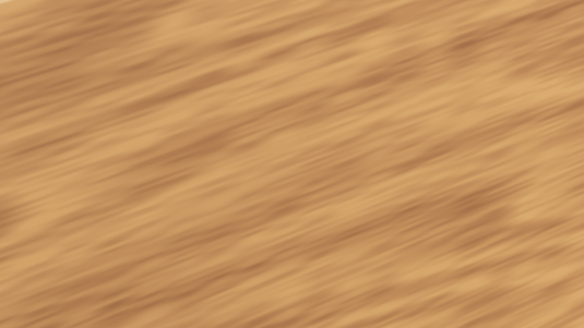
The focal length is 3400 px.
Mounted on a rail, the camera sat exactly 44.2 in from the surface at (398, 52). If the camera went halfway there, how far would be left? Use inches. 22.1 in.
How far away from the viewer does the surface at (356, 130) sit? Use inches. ~43.7 in.
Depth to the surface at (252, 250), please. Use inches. ~42.4 in.
